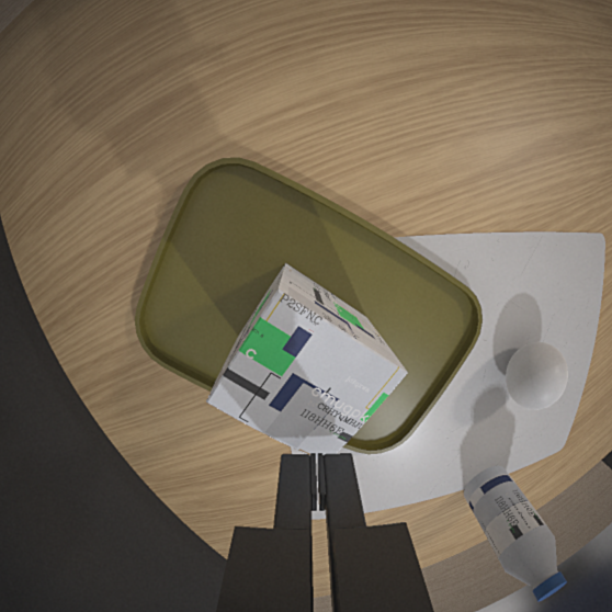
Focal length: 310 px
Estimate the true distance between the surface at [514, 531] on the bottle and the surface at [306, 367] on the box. Approximately 265 mm.
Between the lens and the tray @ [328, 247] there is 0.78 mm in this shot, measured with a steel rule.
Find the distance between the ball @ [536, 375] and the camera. Approximately 178 mm.
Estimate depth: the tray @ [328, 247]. I think there's been a mix-up: it looks like 194 mm, not 0.78 mm.
